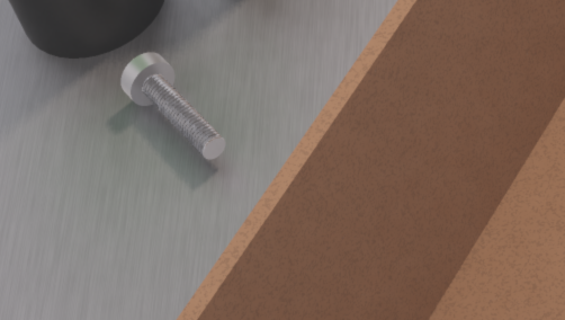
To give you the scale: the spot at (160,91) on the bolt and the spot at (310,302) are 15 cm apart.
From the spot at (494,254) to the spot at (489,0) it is 8 cm.
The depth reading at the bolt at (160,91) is 58.3 cm.
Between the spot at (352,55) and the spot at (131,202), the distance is 8.6 cm.
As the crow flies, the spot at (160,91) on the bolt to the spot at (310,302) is 15 cm.
